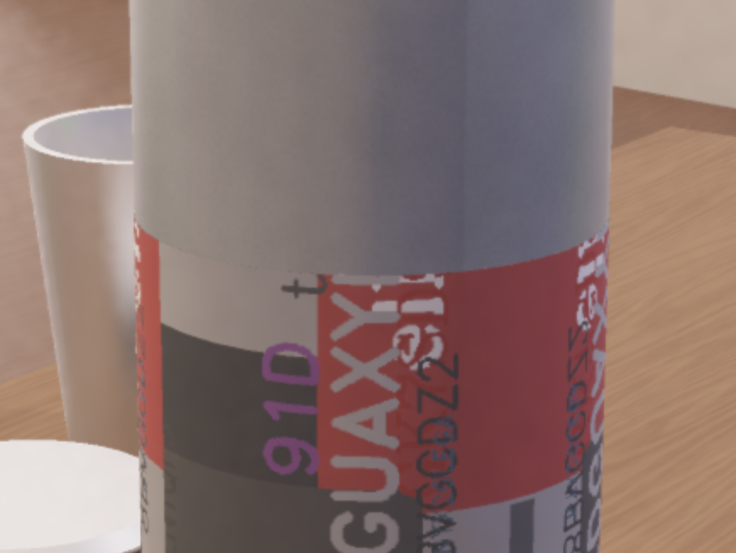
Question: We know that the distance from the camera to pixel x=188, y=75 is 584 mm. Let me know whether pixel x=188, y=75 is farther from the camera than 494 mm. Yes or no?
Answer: yes

